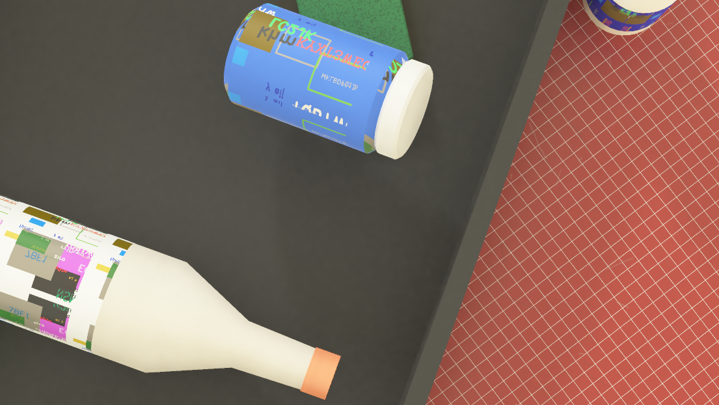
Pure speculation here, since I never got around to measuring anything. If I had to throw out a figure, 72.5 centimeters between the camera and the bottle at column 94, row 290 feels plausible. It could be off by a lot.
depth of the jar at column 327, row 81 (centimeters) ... 91.8
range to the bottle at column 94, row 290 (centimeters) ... 93.9
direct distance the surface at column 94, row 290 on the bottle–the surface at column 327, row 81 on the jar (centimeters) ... 19.6
